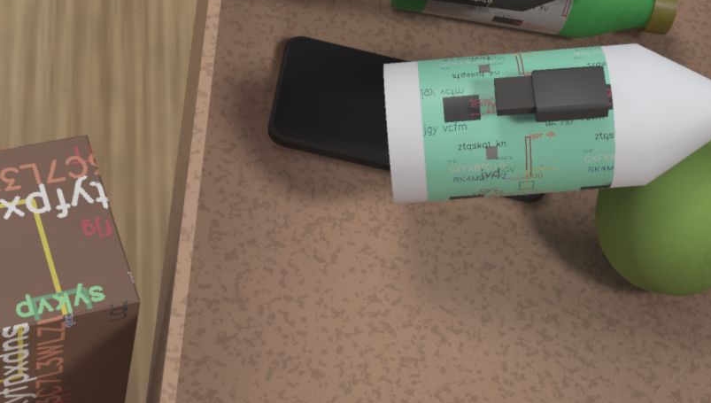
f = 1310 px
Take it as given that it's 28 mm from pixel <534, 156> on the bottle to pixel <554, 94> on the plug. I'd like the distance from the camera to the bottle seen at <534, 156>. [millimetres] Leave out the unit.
510
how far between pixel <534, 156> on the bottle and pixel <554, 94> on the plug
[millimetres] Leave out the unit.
28
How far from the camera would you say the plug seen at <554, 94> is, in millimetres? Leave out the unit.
496
